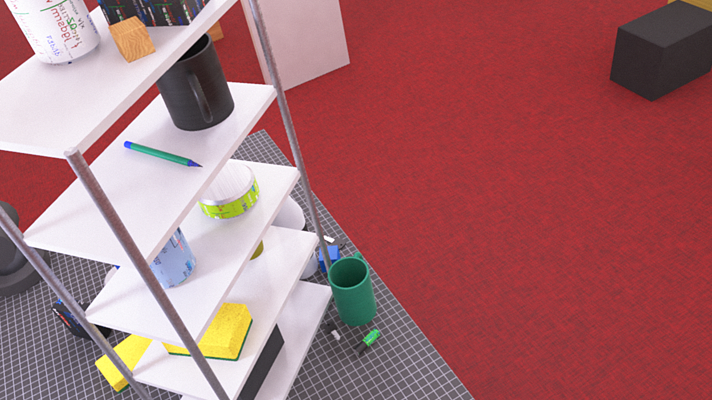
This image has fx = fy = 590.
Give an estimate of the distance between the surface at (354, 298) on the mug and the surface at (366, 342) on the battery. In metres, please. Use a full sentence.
The distance from the surface at (354, 298) on the mug to the surface at (366, 342) on the battery is 0.074 meters.

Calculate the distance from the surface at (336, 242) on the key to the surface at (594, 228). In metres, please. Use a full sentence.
Taking depth into account, the surface at (336, 242) on the key and the surface at (594, 228) are 1.137 meters apart.

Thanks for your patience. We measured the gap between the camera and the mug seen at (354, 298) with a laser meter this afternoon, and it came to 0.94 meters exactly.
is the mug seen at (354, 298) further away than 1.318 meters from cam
Nope

